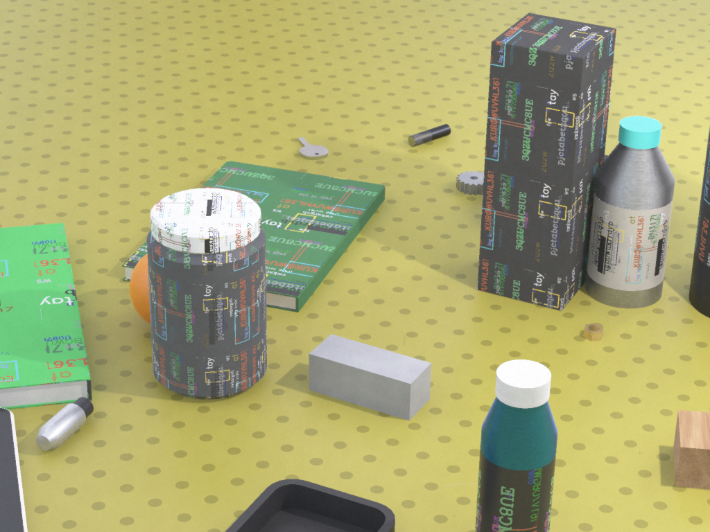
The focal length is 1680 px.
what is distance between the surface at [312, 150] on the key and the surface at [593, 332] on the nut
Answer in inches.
15.1
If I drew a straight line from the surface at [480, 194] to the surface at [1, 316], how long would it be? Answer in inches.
17.1
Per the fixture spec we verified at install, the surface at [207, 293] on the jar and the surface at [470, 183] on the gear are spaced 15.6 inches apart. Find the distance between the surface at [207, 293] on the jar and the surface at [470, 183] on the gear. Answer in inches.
15.6
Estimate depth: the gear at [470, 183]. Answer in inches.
55.9
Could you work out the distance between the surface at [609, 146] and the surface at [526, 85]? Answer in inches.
14
